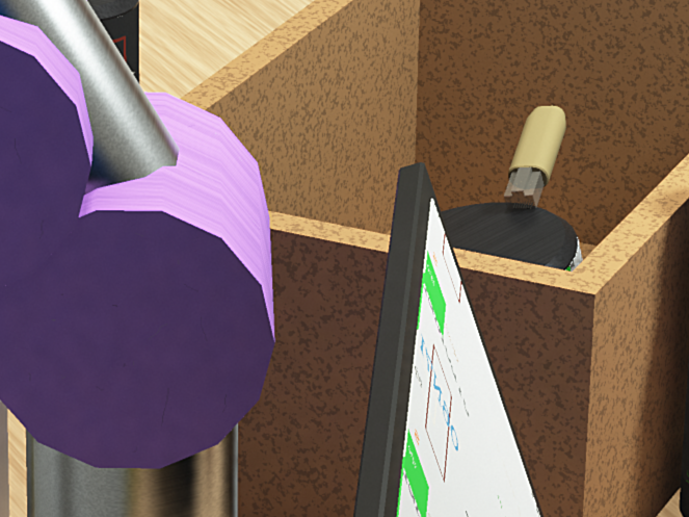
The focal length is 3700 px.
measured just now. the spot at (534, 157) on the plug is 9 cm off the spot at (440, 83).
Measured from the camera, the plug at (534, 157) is 107 cm away.
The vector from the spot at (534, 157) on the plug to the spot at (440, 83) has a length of 9 cm.
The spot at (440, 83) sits 115 cm from the camera.
